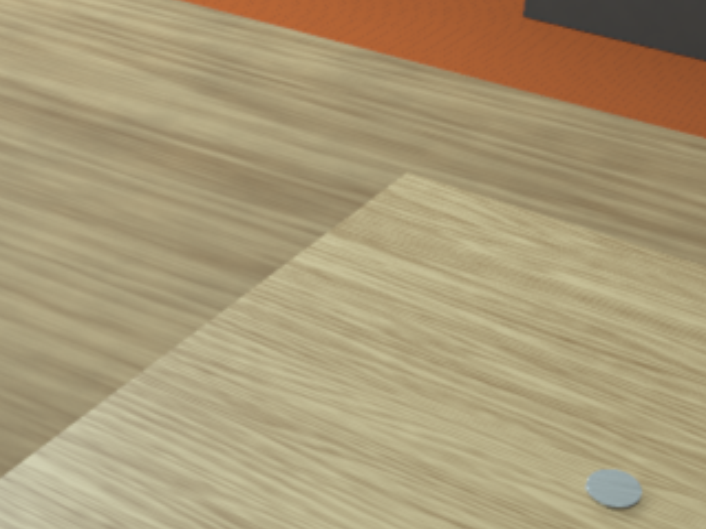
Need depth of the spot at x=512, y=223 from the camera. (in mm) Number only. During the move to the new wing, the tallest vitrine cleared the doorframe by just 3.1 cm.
618
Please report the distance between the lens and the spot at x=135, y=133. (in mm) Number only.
697
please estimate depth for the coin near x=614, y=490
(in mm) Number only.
436
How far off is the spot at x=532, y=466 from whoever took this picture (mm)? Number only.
450
